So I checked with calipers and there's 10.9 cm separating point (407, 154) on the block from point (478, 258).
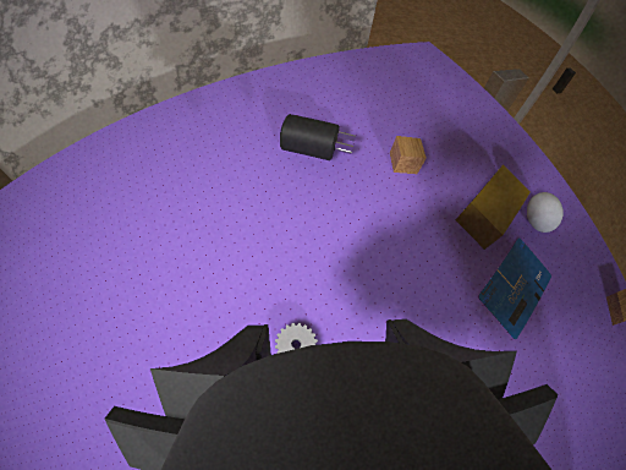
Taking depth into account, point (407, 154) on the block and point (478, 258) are 10.9 cm apart.
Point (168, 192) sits 24.3 cm from the camera.
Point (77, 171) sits 24.8 cm from the camera.
